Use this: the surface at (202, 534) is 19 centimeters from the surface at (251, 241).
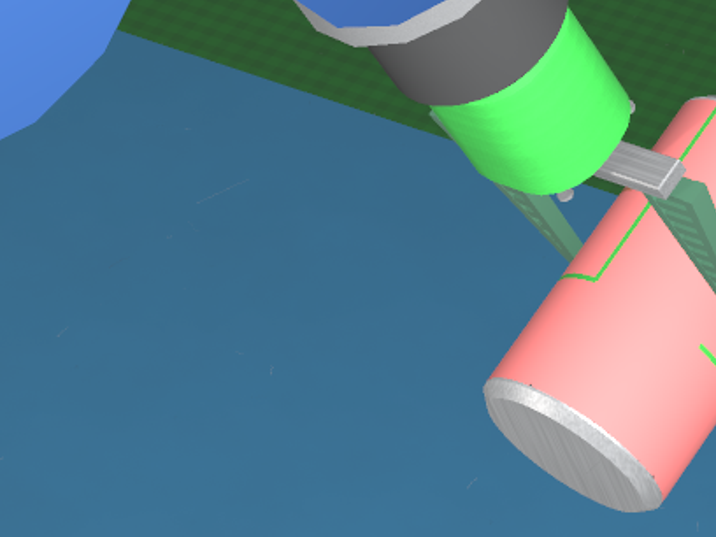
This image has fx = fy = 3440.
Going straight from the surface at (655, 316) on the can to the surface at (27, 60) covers 32 centimeters.
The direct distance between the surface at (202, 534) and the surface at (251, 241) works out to 19 centimeters.
